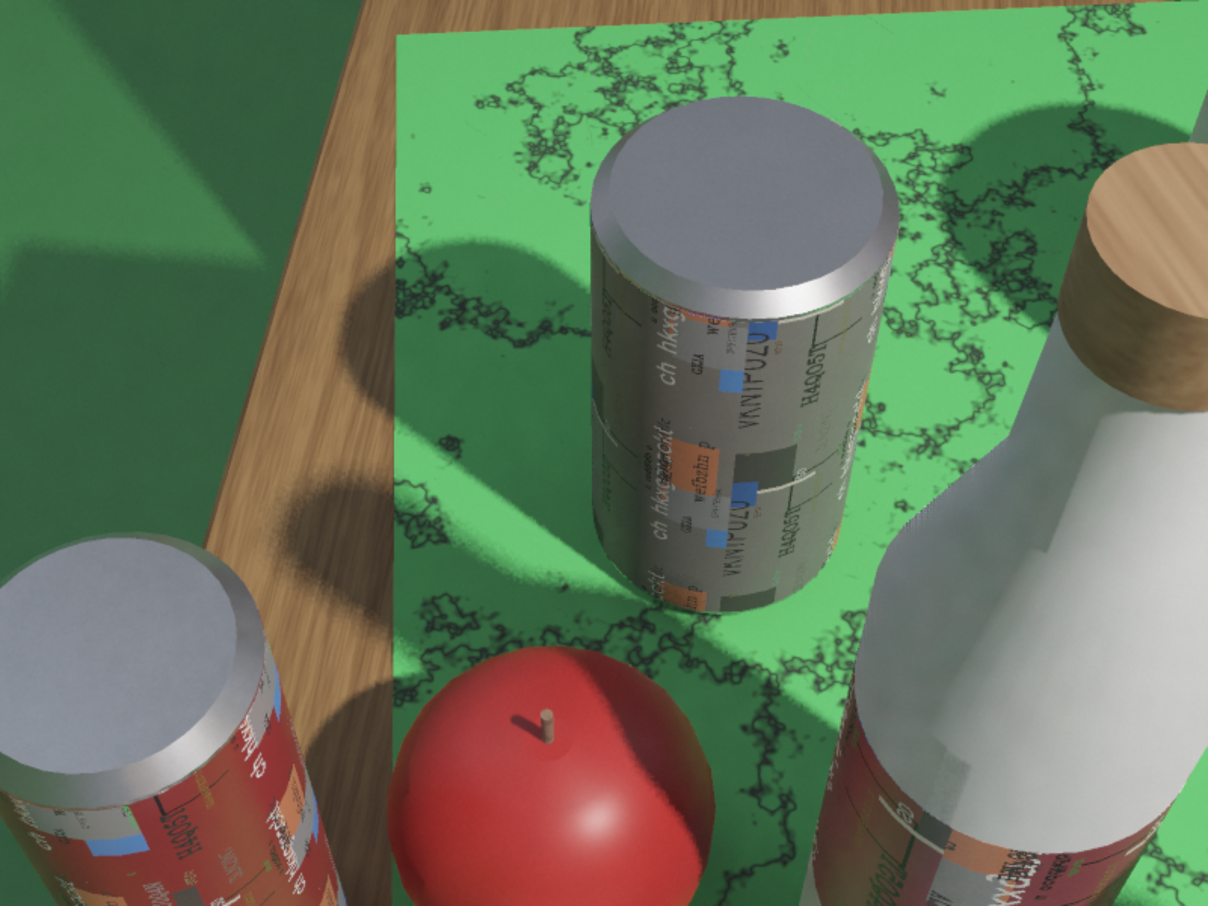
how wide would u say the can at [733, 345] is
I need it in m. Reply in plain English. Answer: Approximately 0.063 m.
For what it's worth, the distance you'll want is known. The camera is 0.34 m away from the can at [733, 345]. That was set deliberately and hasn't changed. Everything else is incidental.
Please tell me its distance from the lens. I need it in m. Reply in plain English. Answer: I'll go with the given 0.34 m.
